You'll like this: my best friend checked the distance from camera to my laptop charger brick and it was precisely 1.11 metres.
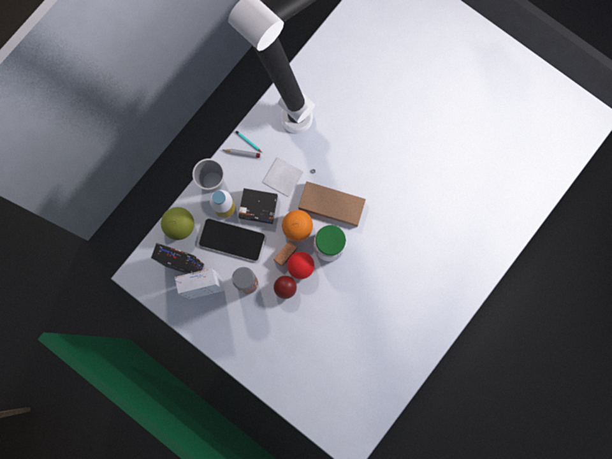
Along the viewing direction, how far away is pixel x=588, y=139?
about 1.91 metres
